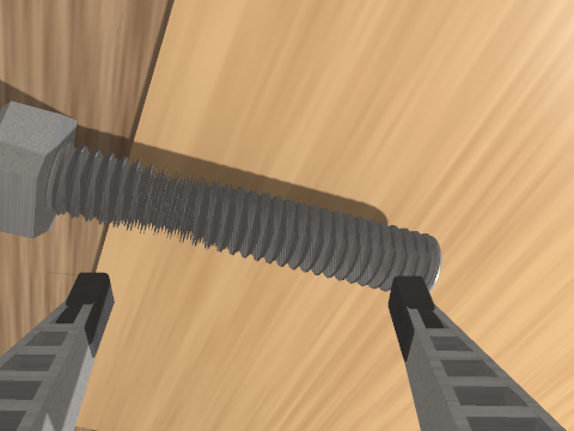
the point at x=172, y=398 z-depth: 207 mm
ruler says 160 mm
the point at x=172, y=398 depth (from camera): 160 mm
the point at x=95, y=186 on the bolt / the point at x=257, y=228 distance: 33 mm
